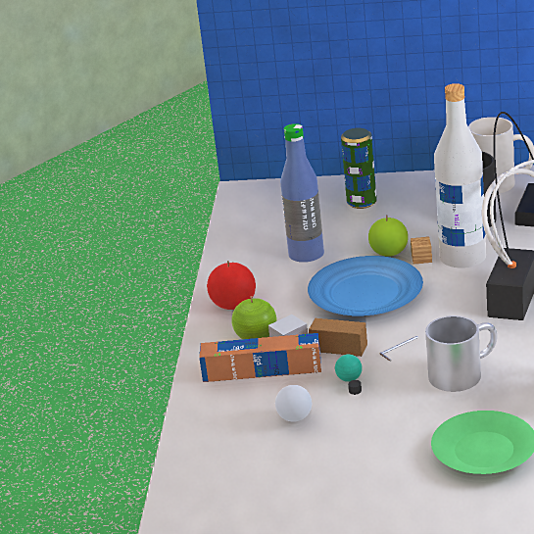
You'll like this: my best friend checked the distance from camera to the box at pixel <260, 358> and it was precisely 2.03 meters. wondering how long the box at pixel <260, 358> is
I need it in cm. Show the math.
Depth = 203.0 cm (as stated)
Edge pixels: (200, 362), (319, 352)
Apparent size = sqrt((319 - 200)^2 + (362 - 352)^2) = 119 px
Focal length ≈ 1610 px
Physical size = depth * apparent size / focal length = 203.0 * 119 / 1610 = 15.0 cm
